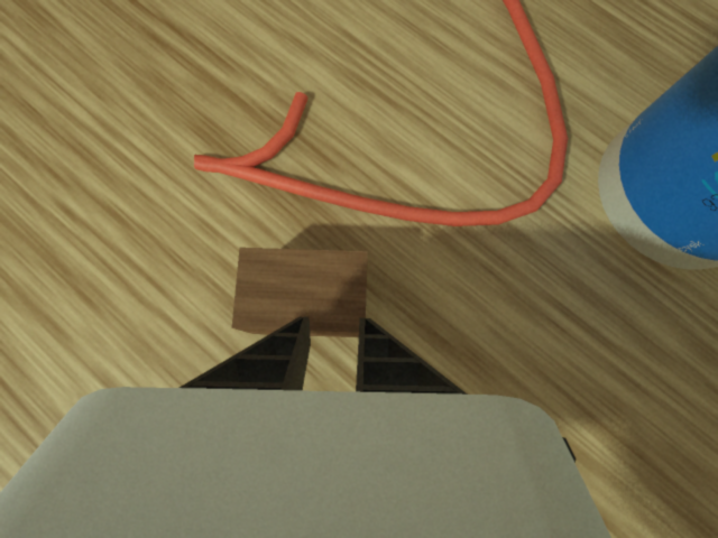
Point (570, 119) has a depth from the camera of 7.4 in.
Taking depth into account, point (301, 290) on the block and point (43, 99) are 6 in apart.
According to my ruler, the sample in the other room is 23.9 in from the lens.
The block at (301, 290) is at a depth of 5.6 in.
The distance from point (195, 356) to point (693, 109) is 7.4 in.
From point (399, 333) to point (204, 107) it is 5.1 in.
